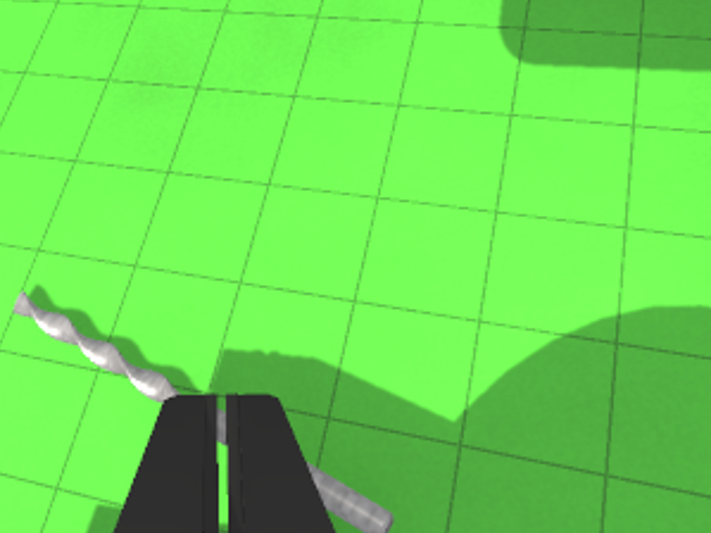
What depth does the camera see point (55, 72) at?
163mm
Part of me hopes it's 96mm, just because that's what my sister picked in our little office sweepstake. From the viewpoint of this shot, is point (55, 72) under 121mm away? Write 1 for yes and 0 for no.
0
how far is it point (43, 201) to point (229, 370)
46mm
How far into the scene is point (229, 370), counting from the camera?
134mm
